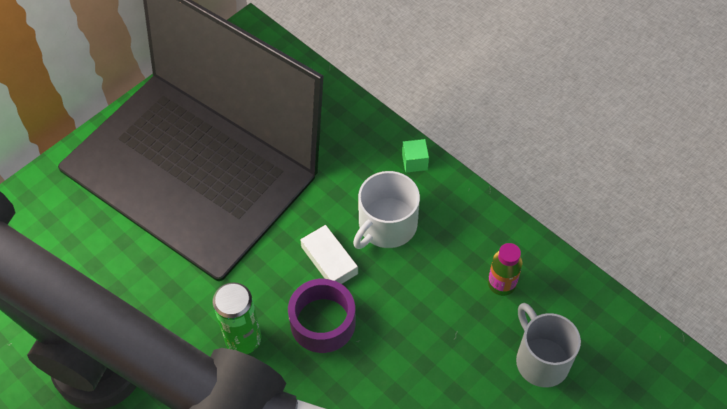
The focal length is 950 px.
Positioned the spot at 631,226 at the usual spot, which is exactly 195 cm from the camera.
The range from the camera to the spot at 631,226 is 195 cm.
